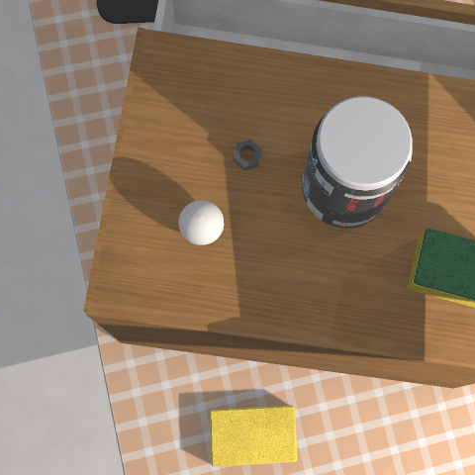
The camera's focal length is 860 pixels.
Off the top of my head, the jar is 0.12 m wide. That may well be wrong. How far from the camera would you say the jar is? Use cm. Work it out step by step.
True size ≈ 8.4 cm
Edges: (309, 150), (404, 174)
Size in pixels = √((404 - 309)² + (174 - 150)²) = 98 px
Depth = focal length · true size / size in pixels = 860 · 8.4 / 98 = 73.7 cm
